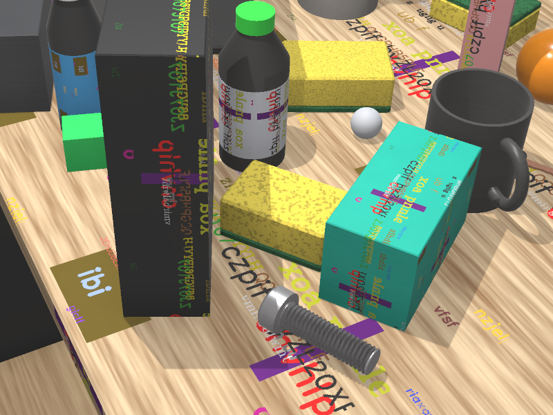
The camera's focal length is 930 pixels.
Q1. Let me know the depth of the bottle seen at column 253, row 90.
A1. Approx. 0.715 m.

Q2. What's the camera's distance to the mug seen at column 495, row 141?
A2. Approx. 0.695 m.

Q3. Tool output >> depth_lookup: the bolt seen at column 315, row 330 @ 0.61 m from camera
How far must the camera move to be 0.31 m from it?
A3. 0.3 m.

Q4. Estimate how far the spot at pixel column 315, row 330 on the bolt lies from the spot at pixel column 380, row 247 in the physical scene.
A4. Approx. 0.069 m.

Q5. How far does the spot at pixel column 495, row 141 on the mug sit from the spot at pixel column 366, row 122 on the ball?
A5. Approx. 0.131 m.

